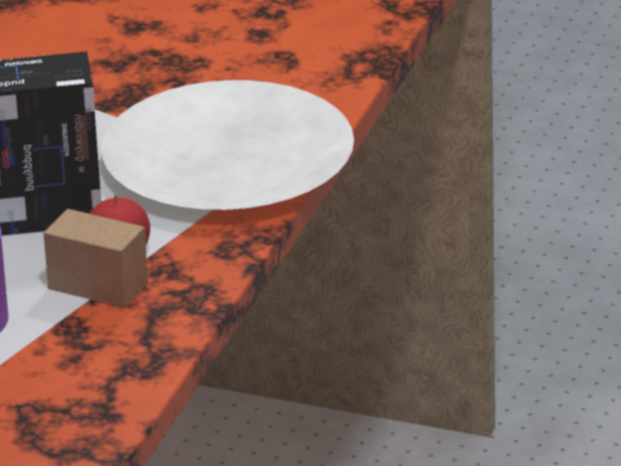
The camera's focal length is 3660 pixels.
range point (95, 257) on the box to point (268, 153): 1 ft
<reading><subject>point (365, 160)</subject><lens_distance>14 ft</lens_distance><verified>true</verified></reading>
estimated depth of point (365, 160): 14 ft
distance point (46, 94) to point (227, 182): 0.8 ft
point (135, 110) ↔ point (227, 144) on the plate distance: 0.3 ft
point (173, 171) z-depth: 12 ft
